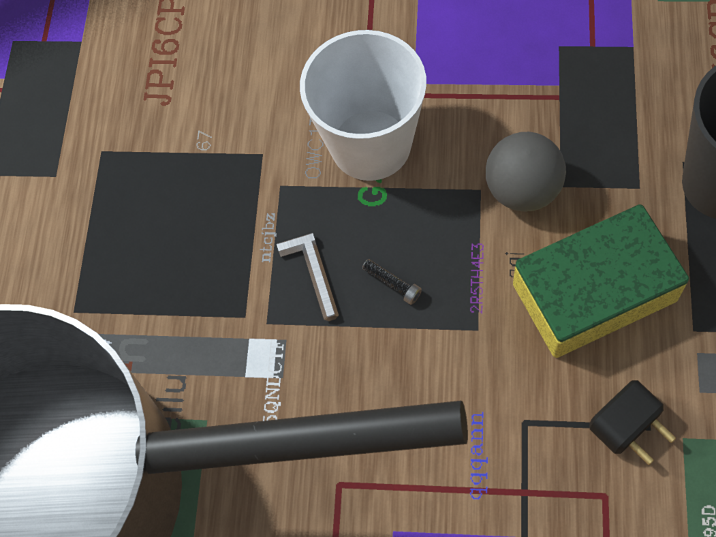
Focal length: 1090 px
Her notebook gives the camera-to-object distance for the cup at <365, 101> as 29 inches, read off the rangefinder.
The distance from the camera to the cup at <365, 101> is 29 inches.
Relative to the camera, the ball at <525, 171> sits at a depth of 26 inches.
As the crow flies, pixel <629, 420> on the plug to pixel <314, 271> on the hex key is 8 inches.
